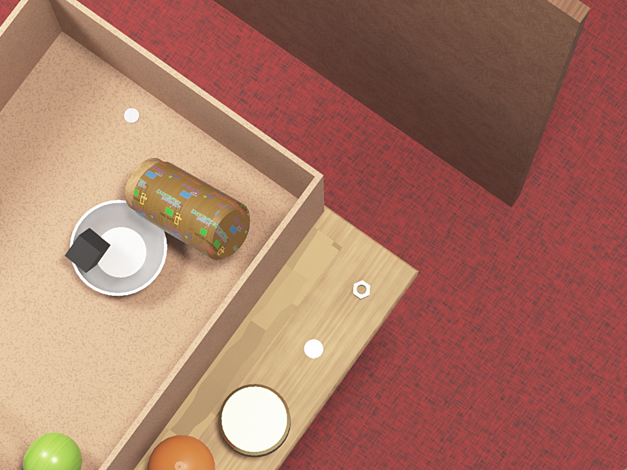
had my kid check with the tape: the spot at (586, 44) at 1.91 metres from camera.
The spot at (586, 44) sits 1.91 metres from the camera.
